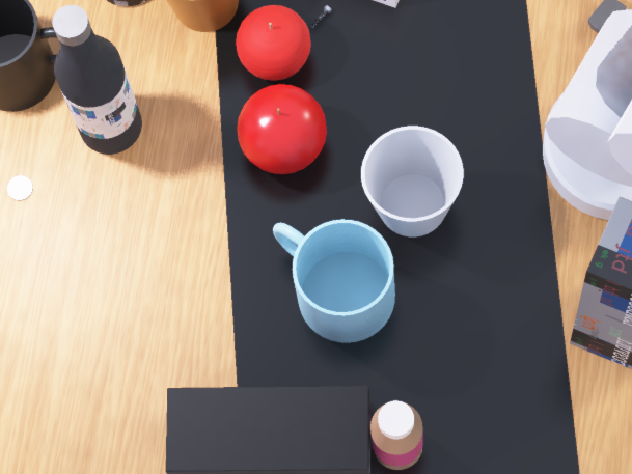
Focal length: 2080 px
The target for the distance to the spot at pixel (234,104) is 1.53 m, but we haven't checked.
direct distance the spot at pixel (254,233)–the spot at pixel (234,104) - 0.13 m
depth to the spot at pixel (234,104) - 1.95 m
